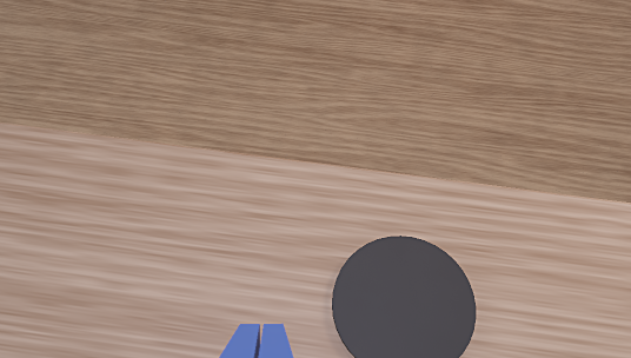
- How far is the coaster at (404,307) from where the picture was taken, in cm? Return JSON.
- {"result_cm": 38.5}
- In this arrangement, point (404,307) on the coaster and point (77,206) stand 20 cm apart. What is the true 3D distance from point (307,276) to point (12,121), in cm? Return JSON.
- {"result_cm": 113.5}
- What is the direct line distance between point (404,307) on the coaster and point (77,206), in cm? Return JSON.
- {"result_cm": 20}
